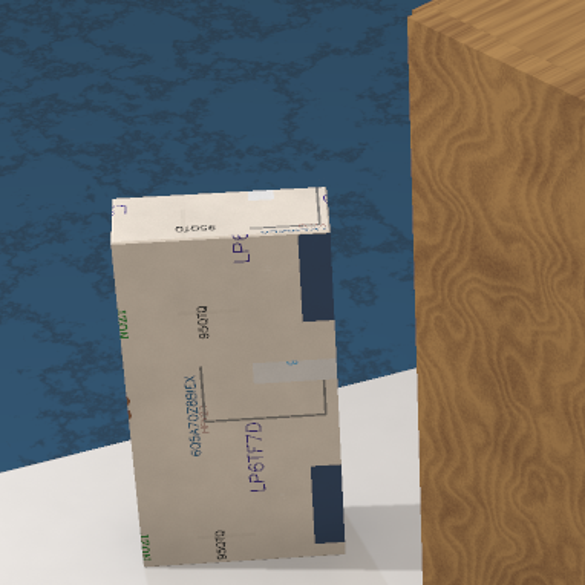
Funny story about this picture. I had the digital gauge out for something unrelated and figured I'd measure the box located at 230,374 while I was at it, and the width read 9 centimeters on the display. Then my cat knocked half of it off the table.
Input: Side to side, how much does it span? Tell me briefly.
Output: I'll go with the given 9 centimeters.
